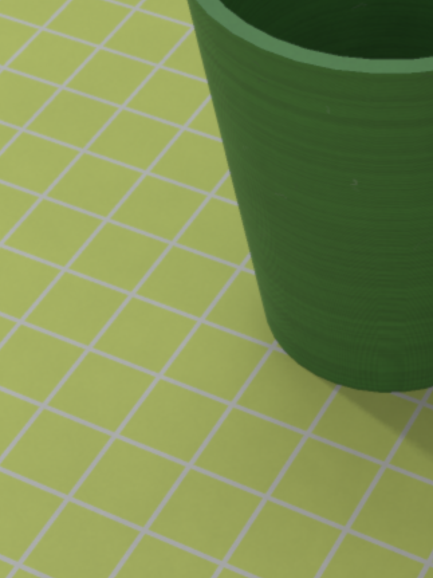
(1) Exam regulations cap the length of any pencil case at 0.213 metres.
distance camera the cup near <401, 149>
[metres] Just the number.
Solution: 0.27
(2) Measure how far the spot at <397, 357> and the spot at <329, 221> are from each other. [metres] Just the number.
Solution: 0.038
